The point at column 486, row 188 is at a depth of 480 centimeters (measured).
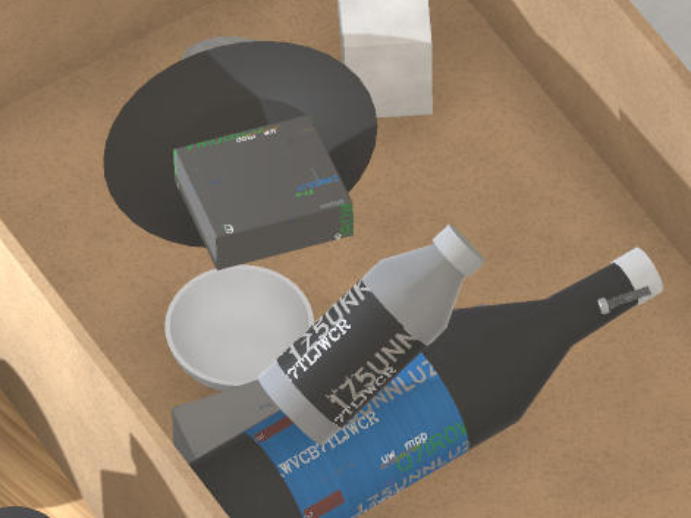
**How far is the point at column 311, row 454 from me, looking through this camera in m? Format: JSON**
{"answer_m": 4.55}

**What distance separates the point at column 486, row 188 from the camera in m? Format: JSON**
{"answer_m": 4.8}

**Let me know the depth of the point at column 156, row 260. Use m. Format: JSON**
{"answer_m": 4.77}

